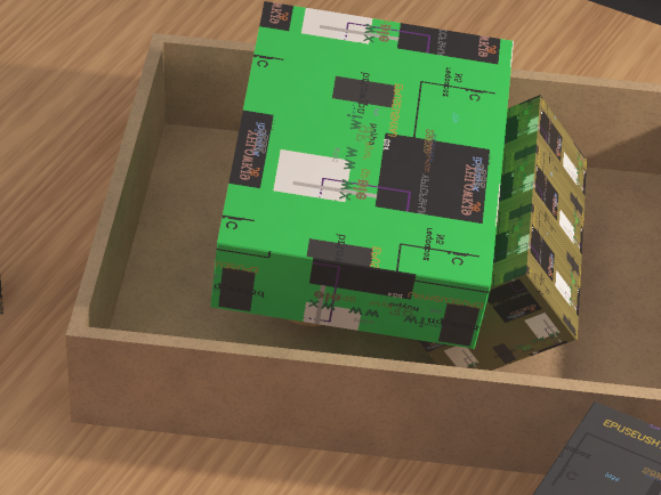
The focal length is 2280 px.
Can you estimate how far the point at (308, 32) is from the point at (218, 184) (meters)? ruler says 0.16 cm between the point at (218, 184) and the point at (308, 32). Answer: I think there's been a mix-up: it looks like 0.16 m, not 0.16 cm.
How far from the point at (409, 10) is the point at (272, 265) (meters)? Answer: approx 0.43 m
